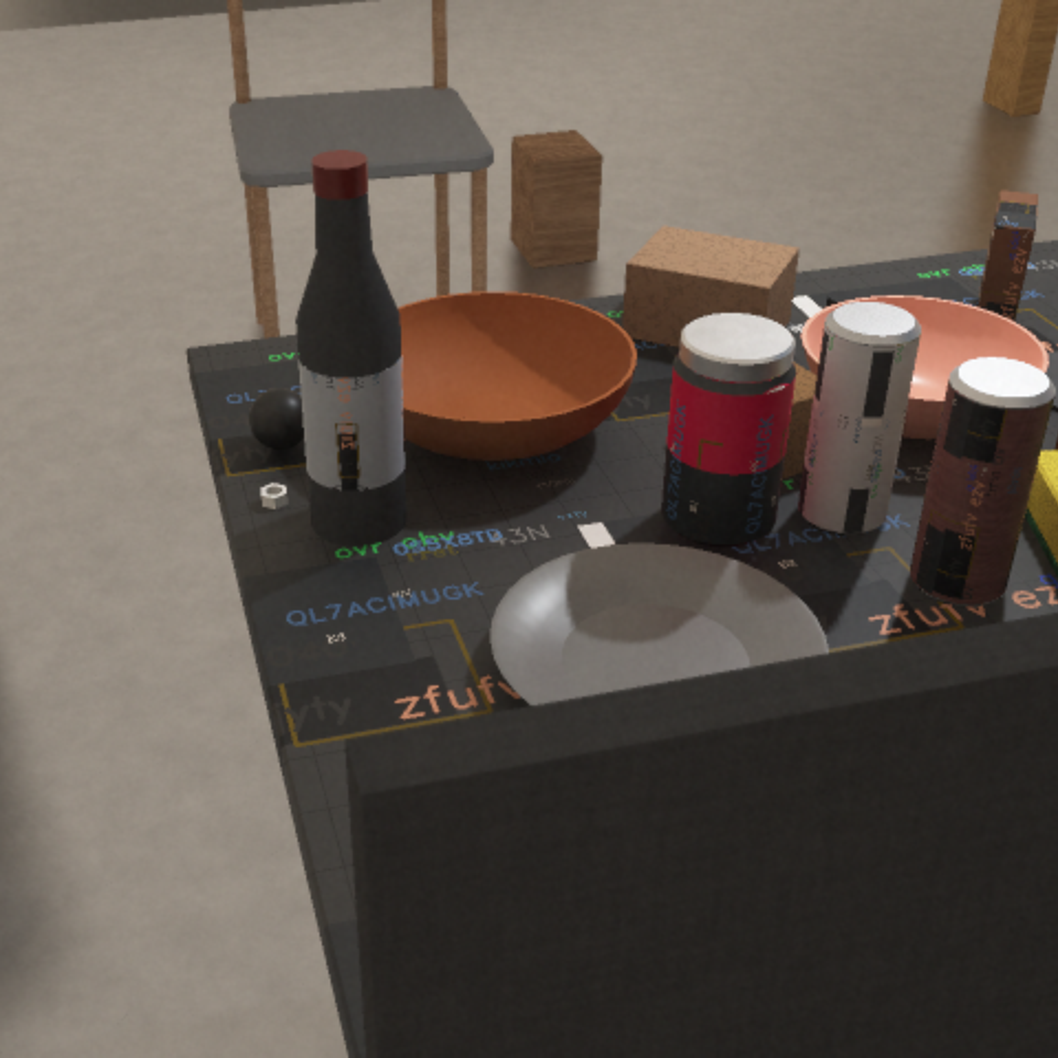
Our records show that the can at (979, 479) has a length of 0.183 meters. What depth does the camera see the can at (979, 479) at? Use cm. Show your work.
Real size = 18.3 cm (your figure)
Edge pixels: (948, 601), (1008, 360)
Size in pixels = √((1008 − 948)² + (601 − 360)²) = 248 px
Focal length ≈ 1430 px
Distance = focal length × real size ÷ size in pixels = 1430 × 18.3 ÷ 248 = 105.5 cm
